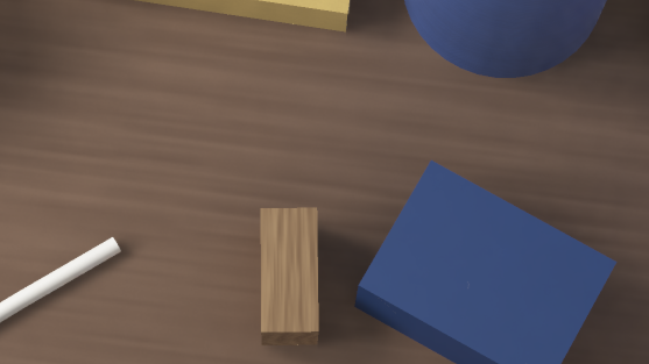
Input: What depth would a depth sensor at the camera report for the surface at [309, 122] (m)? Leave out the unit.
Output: 0.677
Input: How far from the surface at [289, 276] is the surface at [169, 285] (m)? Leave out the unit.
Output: 0.045
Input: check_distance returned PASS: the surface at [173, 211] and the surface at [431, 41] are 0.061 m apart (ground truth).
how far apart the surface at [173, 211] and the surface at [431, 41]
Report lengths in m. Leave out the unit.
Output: 0.061
